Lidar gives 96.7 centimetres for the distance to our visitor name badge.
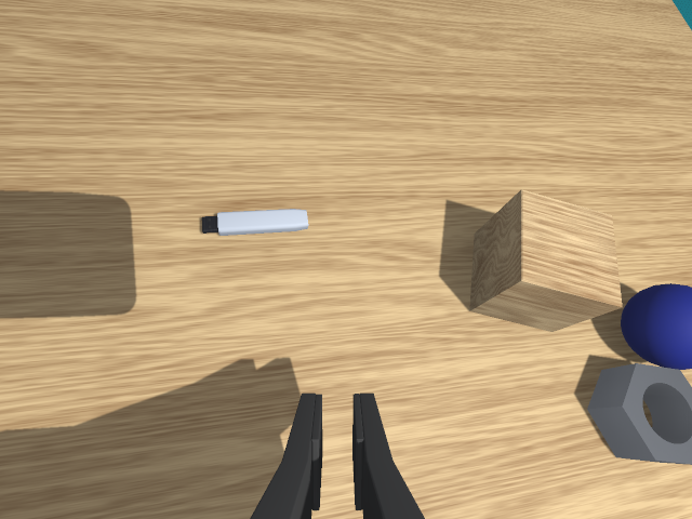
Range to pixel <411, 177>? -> Maybe 22 centimetres.
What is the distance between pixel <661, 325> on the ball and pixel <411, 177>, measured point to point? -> approx 13.4 centimetres
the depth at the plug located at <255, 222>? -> About 18.5 centimetres.
